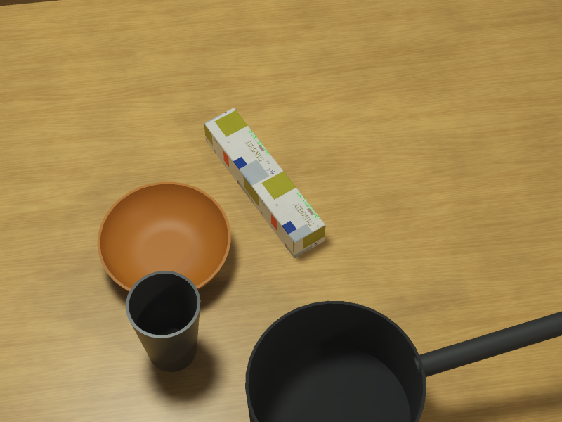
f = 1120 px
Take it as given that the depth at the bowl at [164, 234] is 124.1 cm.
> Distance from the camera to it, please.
124.1 cm
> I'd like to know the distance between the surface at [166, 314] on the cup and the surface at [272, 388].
13.3 cm
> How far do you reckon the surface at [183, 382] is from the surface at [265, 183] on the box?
23.7 cm
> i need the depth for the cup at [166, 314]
115.9 cm
